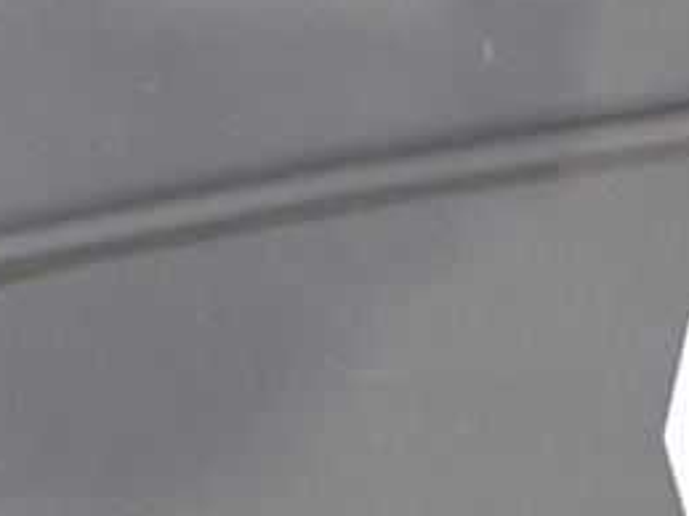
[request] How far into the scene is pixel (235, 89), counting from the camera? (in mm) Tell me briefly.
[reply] Depth: 218 mm.
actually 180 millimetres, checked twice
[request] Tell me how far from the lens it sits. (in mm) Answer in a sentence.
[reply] It's 180 mm away.
